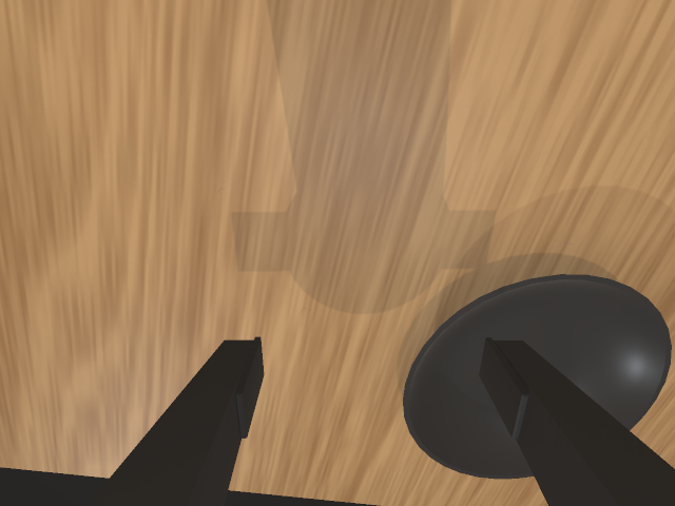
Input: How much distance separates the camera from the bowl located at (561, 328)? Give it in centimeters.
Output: 21.5
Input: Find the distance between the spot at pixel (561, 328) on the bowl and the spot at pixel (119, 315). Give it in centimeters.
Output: 25
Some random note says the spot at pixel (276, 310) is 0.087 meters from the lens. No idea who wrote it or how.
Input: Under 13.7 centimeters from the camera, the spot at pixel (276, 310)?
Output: Nope.
